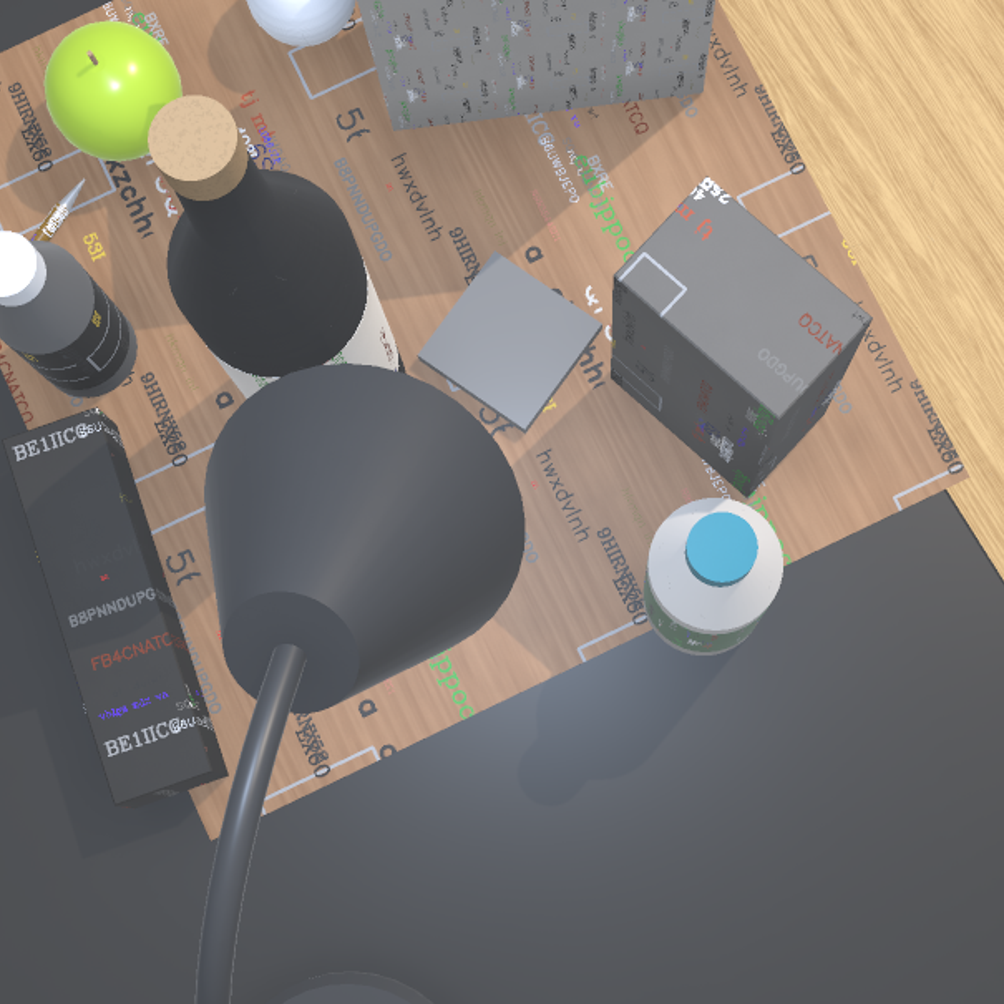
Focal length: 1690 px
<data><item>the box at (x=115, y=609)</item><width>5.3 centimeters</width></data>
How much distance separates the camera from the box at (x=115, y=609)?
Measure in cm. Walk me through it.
True span ≈ 5.3 cm (your figure)
Edges: (60, 625), (168, 591)
Span in pixels = √((168 − 60)² + (625 − 591)²) = 113 px
Depth = focal length × true span / span in pixels = 1690 × 5.3 / 113 = 79.3 cm
